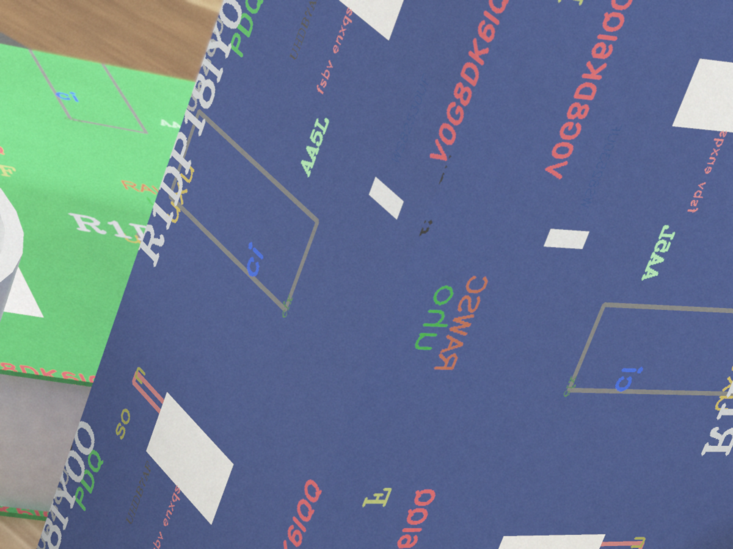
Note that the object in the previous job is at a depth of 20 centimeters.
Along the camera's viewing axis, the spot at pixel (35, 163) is 63.3 centimeters out.
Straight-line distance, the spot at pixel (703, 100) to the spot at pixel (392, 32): 4.7 centimeters.
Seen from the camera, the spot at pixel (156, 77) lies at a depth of 71.1 centimeters.
